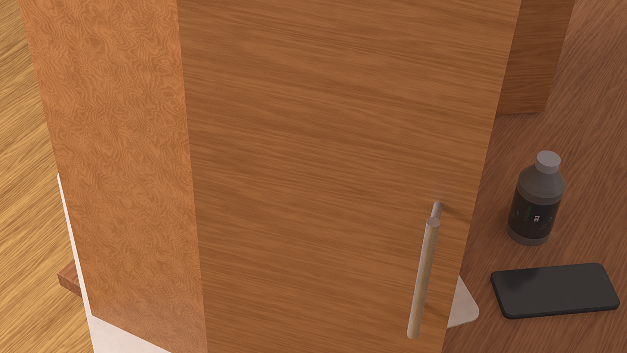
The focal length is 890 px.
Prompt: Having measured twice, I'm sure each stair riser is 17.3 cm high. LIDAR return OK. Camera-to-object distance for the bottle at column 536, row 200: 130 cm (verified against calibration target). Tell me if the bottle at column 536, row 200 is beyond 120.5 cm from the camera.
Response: yes

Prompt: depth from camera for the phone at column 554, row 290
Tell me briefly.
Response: The distance from the camera to the phone at column 554, row 290 is 129.4 cm.

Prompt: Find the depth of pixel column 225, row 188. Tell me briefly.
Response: Seen from the camera, pixel column 225, row 188 lies at a depth of 91.3 cm.

